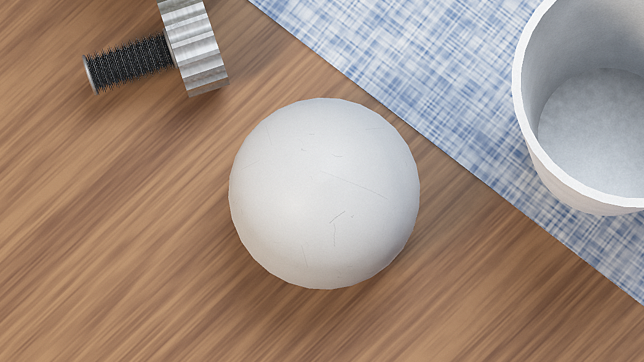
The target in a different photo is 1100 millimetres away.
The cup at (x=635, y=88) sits 852 millimetres from the camera.
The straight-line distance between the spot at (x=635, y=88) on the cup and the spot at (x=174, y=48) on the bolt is 168 millimetres.
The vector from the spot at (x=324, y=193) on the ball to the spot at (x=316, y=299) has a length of 72 millimetres.
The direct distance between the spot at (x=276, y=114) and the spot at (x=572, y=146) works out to 114 millimetres.
